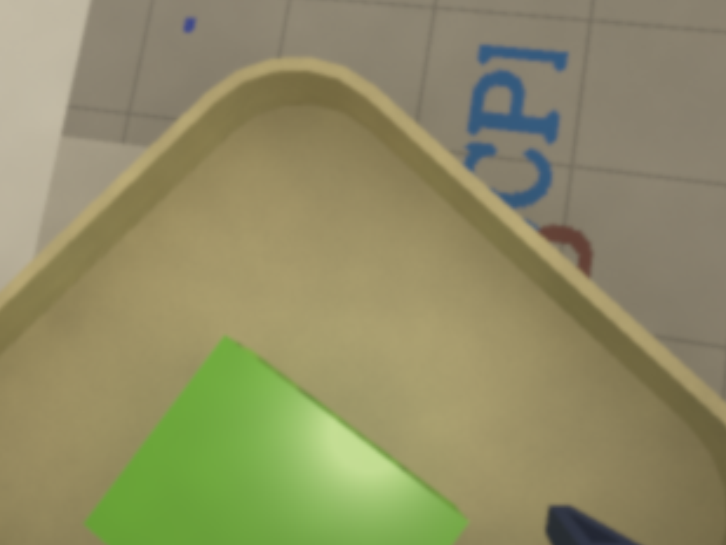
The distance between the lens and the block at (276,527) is 6 inches.
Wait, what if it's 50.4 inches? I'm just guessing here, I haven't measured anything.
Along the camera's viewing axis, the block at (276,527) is 6 inches out.
